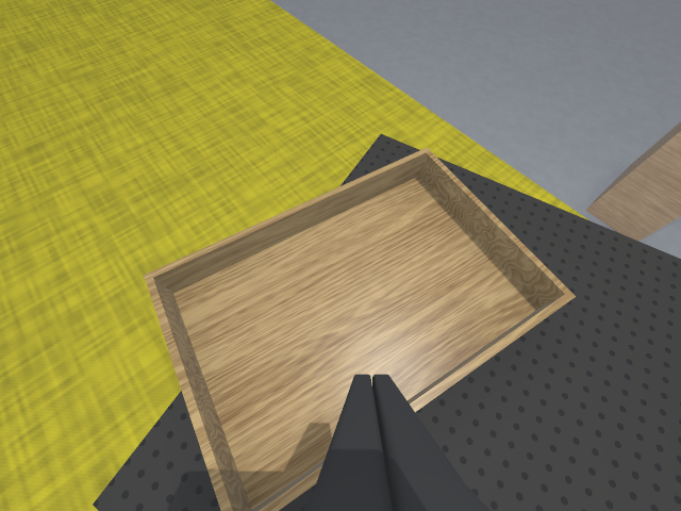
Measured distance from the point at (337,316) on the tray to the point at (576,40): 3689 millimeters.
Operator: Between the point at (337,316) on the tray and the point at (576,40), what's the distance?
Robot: I get 3689 millimeters.
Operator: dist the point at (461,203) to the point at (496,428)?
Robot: I get 213 millimeters.
